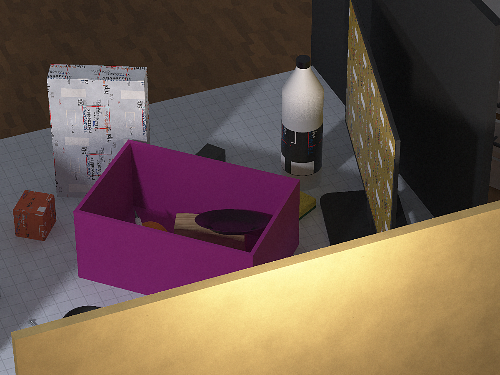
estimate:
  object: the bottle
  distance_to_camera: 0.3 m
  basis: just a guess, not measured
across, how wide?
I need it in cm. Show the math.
Distance from the camera: about 381.3 cm
Endpoints: (281, 122), (322, 123)
Size in the image = sqrt((322 - 281)^2 + (123 - 122)^2) = 41 px
Focal length: about 1810 px
Physical size = distance from the camera * size in the image / focal length = 381.3 * 41 / 1810 = 8.6 cm
